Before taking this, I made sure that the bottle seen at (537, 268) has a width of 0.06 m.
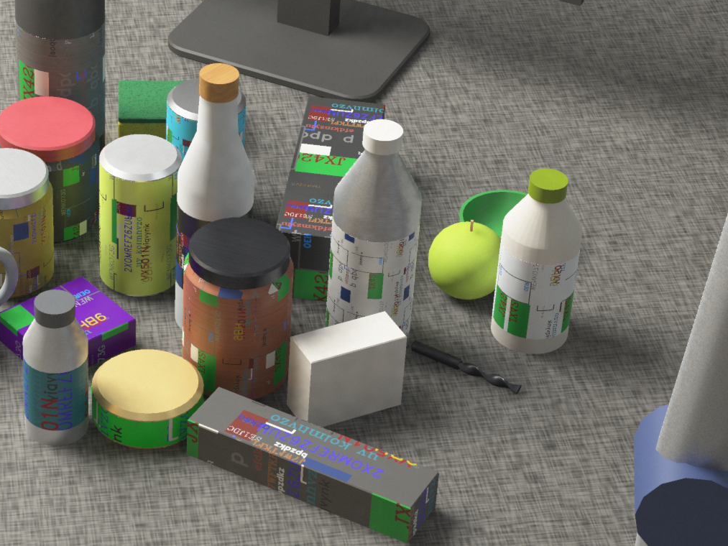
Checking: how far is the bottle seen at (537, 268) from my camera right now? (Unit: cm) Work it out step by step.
True span = 6.0 cm (from the question)
Opposite edges: (499, 256), (577, 265)
Span in the image = √((577 - 499)² + (265 - 256)²) = 79 px
Focal length ≈ 2330 px
Distance from the camera = focal length × true span / span in the image = 2330 × 6.0 / 79 = 177.0 cm
